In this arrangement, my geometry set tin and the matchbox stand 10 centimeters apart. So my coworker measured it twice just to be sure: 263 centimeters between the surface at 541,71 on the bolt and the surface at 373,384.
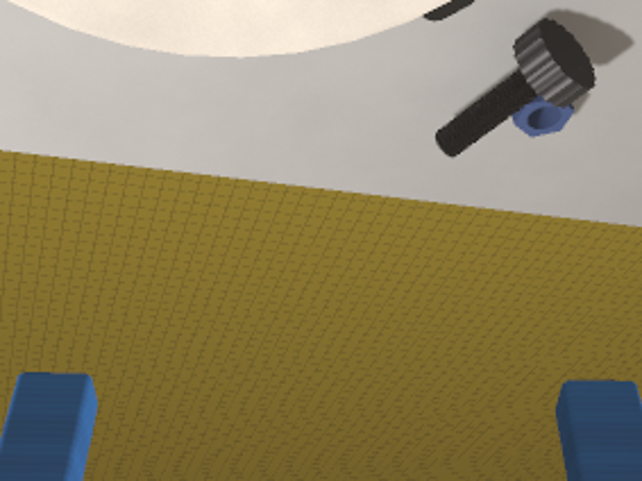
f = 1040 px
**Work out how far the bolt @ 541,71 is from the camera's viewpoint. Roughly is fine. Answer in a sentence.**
The range from the camera to the bolt @ 541,71 is 38 centimeters.

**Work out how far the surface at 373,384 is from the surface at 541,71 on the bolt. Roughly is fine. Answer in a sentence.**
From the surface at 541,71 on the bolt to the surface at 373,384 it is 263 centimeters.

